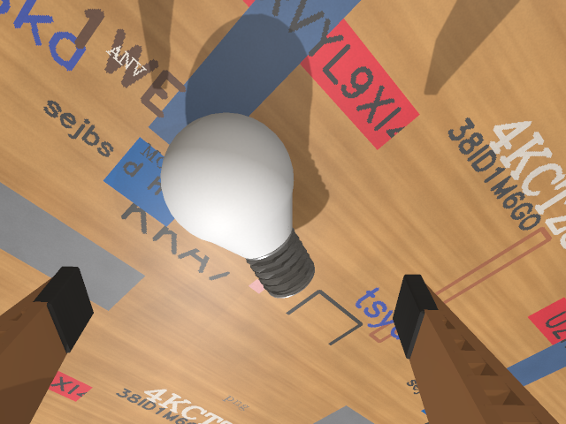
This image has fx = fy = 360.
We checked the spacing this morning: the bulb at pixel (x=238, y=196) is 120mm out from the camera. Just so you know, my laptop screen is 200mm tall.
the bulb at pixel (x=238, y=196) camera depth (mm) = 120
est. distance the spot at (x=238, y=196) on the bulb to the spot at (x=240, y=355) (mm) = 154
